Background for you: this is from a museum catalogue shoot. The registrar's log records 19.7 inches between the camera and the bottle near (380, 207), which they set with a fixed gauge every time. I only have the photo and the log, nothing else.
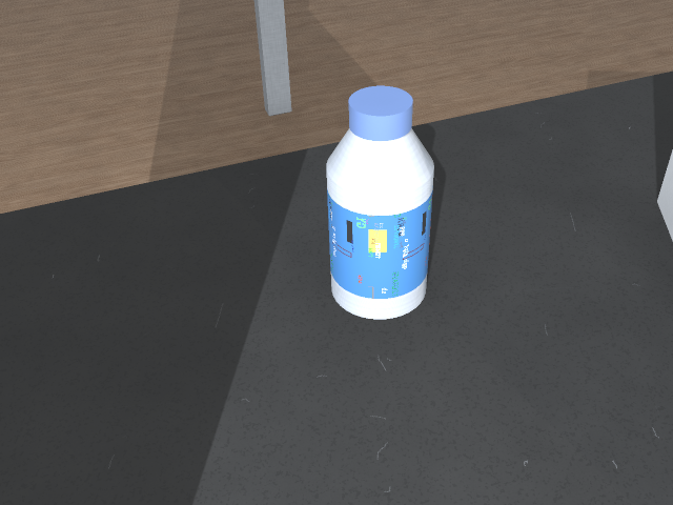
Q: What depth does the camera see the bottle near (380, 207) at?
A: 19.7 inches
